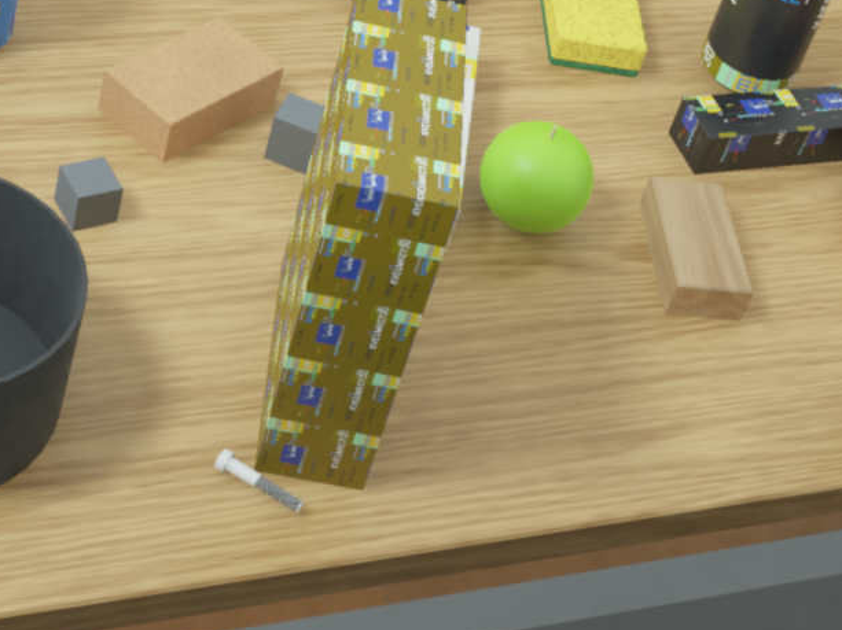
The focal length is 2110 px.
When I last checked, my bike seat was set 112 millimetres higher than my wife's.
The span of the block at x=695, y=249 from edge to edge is 60 millimetres.
